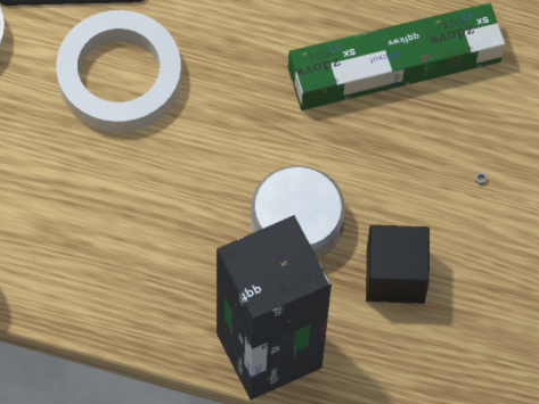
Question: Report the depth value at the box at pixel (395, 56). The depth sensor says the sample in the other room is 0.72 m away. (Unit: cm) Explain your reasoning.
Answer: Physical span ~ 5.5 cm
Edges: (389, 26), (403, 85)
Span in pixels = sqrt((403 - 389)**2 + (85 - 26)**2) = 61 px
Focal length ~ 2400 px
Distance = focal length * physical span / span in pixels = 2400 * 5.5 / 61 = 216.4 cm
